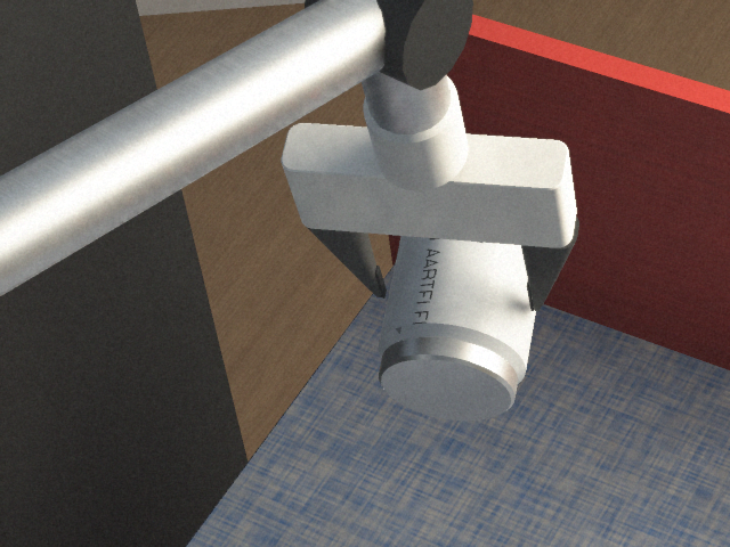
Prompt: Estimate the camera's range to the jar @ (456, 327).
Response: 46.1 inches

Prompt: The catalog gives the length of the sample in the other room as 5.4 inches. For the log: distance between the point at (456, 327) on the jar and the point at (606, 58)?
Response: 14.4 inches

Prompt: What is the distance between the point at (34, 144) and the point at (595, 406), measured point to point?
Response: 18.9 inches

